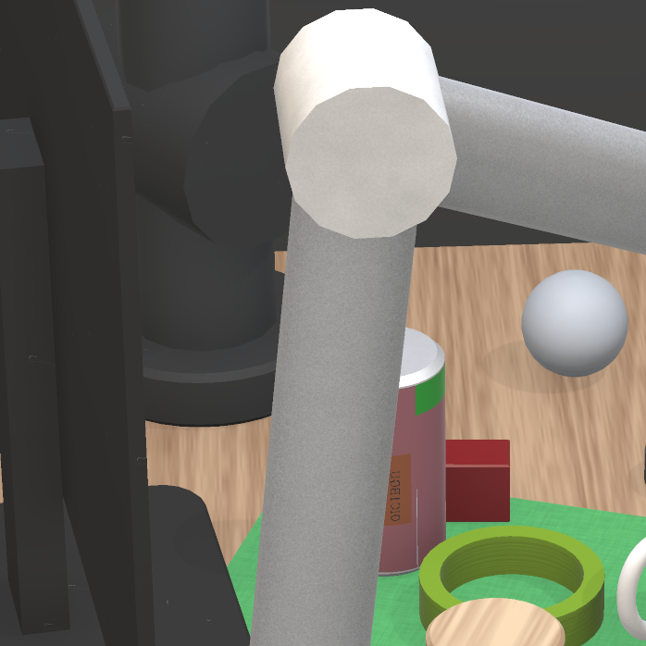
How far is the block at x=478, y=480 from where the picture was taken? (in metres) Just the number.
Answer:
2.4
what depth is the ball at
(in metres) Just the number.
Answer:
2.5
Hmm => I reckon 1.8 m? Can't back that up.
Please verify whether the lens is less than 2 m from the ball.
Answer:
no
